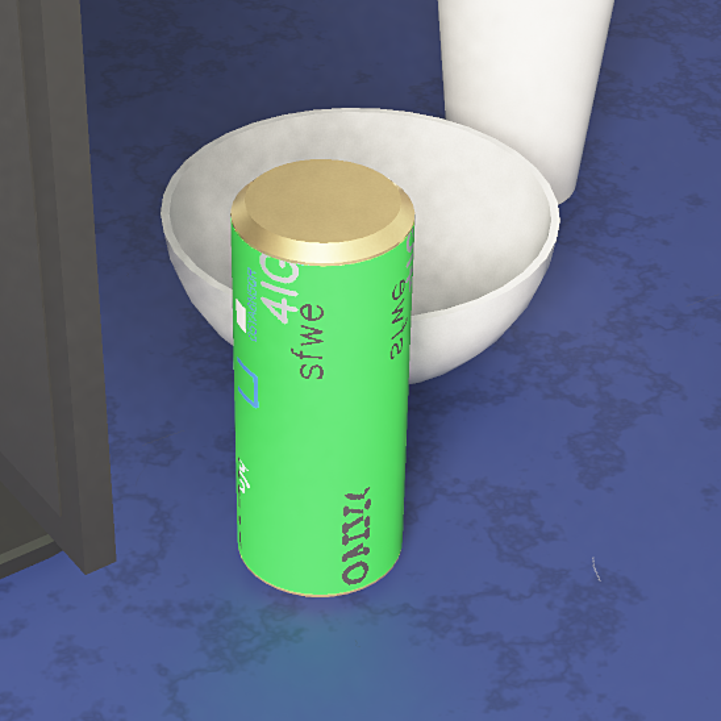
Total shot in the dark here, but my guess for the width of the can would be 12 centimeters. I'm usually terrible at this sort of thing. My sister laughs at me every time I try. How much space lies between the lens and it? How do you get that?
Real size: about 5.2 cm
Edge pixels: (234, 378), (408, 378)
Size in the image = 408 - 234 = 174 px
Focal length: about 2140 px
Depth = focal length * real size / size in the image = 2140 * 5.2 / 174 = 64.0 cm
